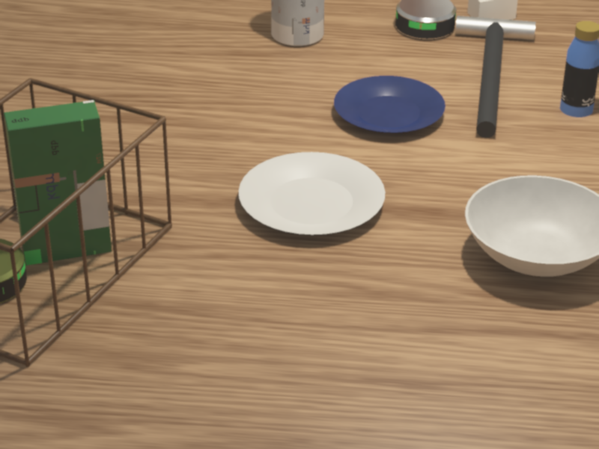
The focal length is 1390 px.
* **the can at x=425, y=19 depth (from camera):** 1.94 meters
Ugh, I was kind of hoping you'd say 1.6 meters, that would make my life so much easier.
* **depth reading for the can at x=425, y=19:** 1.94 meters
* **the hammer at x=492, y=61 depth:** 1.86 meters
